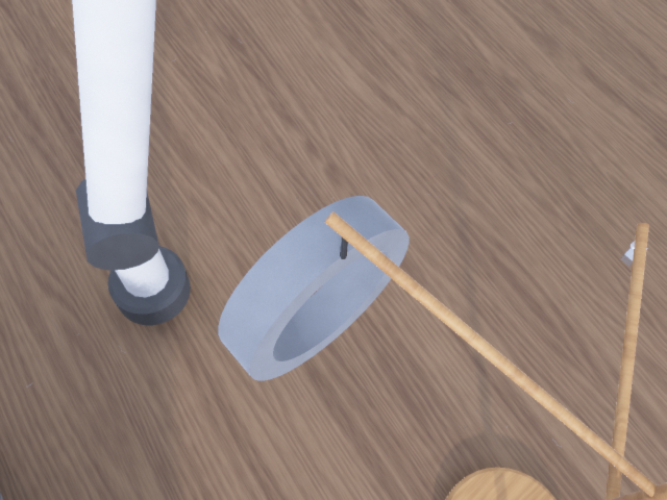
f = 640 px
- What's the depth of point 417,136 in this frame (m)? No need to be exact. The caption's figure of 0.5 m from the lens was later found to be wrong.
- 0.7 m
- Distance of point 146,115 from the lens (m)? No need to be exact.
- 0.38 m
